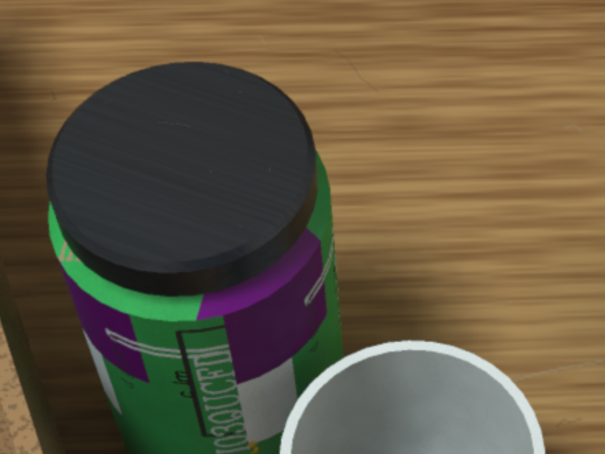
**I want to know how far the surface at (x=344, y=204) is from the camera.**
approx. 552 mm

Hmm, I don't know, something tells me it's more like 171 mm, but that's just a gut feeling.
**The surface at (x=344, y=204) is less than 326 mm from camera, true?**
nope

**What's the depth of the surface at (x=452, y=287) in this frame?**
approx. 527 mm

